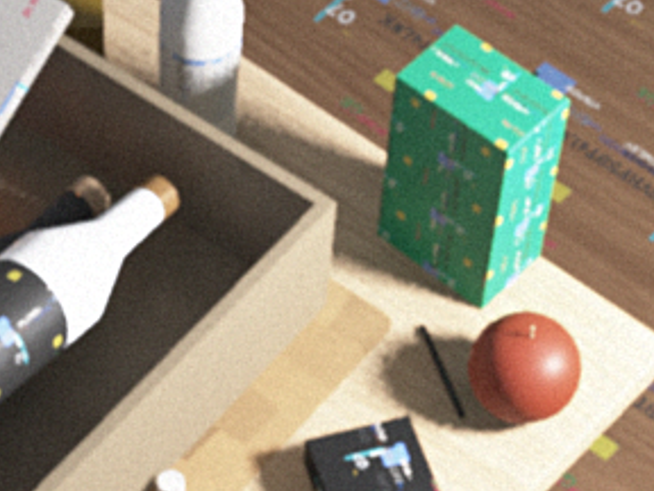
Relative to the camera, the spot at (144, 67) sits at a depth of 2.18 m.
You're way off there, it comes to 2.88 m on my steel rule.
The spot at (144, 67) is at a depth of 2.88 m.
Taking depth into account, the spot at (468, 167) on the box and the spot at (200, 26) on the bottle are 0.29 m apart.
